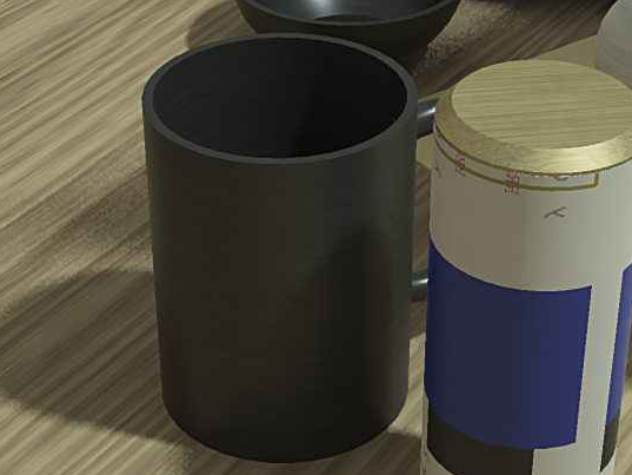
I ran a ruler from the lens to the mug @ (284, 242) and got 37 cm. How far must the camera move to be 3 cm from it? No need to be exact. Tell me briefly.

That would be 34 cm.

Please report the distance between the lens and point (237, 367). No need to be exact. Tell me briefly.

The camera is 39 cm from point (237, 367).

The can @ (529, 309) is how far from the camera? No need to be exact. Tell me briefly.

It's 33 cm away.

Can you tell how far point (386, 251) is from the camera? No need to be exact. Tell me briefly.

The depth is 39 cm.

